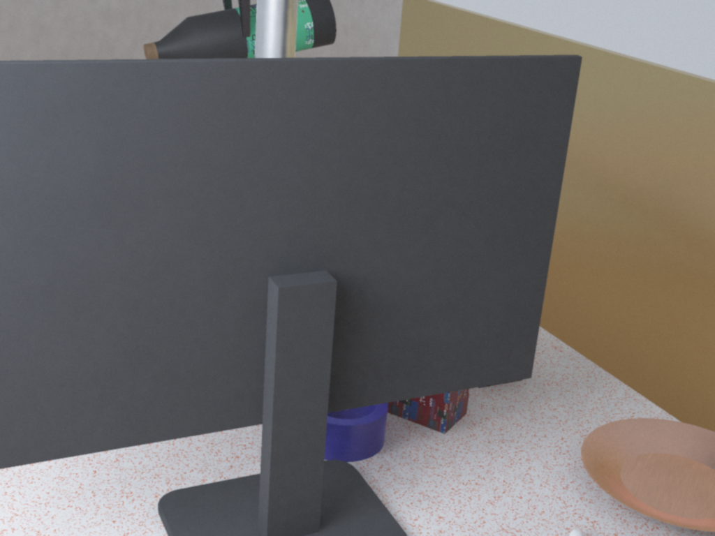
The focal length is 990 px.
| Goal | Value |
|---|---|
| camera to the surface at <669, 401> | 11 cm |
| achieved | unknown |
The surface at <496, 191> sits 94.4 cm from the camera.
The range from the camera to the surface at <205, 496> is 101.7 cm.
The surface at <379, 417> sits 111.3 cm from the camera.
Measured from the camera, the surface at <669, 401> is 172.4 cm away.
